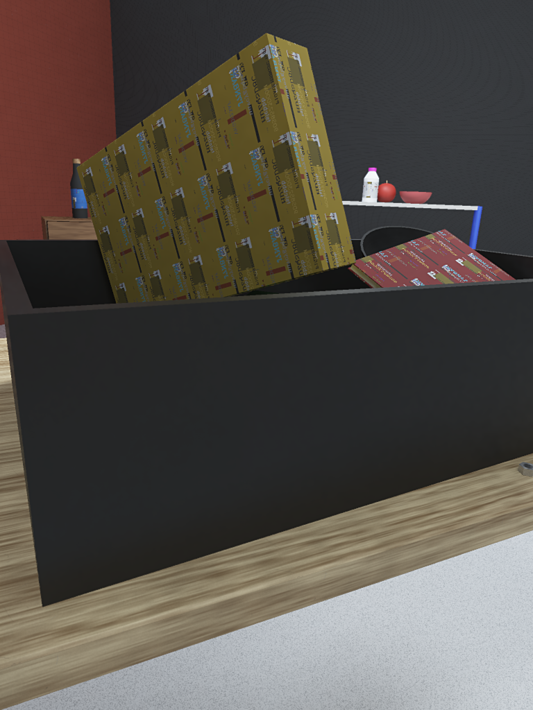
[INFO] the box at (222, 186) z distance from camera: 45cm.
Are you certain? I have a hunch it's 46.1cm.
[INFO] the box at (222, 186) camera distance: 45cm.
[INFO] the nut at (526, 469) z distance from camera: 44.2cm.
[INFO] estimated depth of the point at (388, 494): 40cm.
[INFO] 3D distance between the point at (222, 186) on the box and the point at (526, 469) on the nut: 37.1cm.
